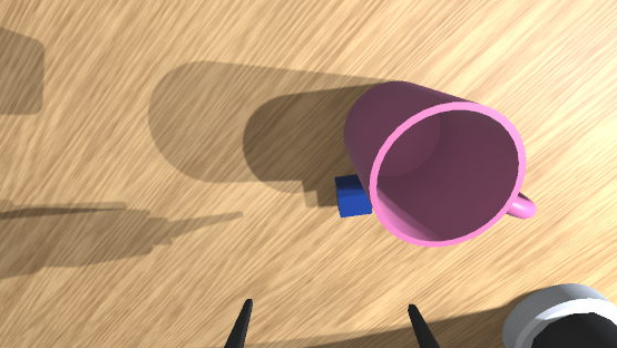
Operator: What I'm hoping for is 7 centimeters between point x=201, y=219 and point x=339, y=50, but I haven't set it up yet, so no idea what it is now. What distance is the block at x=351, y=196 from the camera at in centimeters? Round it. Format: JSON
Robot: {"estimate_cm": 21}
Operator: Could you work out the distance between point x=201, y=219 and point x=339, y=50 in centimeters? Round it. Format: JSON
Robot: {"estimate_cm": 15}
